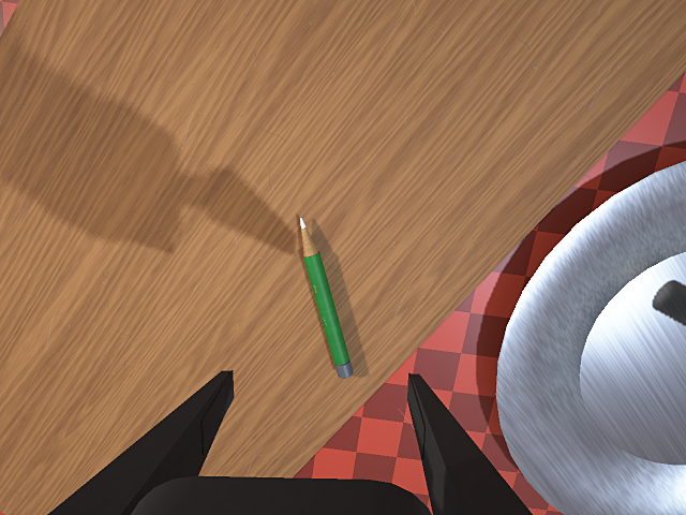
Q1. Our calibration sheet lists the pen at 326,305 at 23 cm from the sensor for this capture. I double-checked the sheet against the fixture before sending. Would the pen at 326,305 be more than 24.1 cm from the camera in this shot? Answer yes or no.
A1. No.

